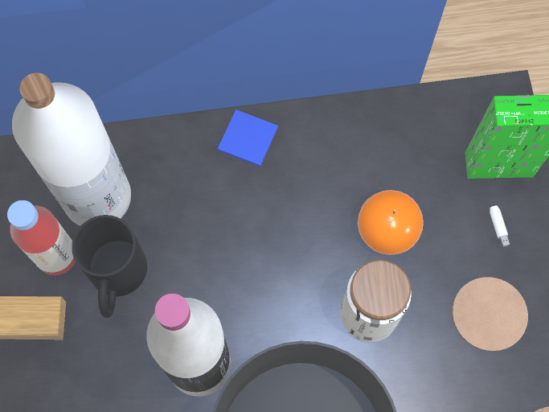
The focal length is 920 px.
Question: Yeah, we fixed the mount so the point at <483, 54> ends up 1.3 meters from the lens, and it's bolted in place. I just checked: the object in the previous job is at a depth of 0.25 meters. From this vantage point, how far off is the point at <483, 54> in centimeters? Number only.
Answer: 130

